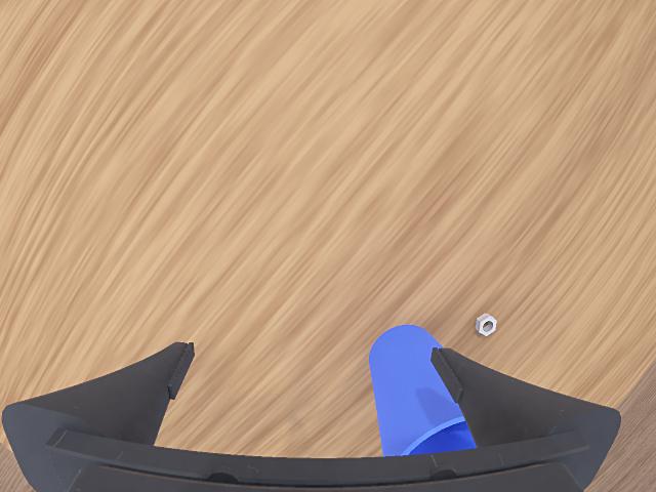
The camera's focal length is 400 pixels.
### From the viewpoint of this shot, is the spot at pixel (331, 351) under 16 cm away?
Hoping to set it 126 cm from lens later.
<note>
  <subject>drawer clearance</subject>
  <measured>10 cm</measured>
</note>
No

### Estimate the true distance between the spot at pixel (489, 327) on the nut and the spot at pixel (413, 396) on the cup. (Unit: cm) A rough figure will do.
Looks like 11 cm.

